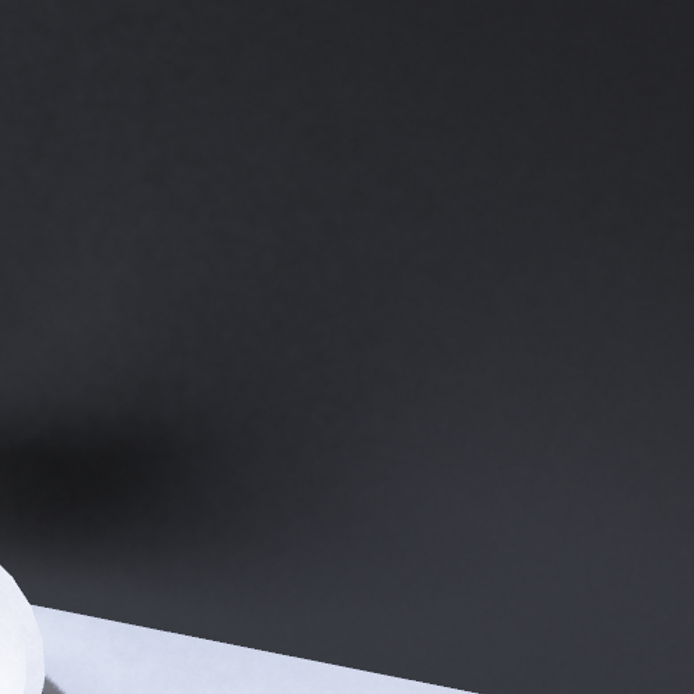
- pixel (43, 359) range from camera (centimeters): 40.5
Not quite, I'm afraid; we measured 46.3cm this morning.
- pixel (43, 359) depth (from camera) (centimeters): 46.3
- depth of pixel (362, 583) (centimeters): 47.7
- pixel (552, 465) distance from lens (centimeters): 44.6
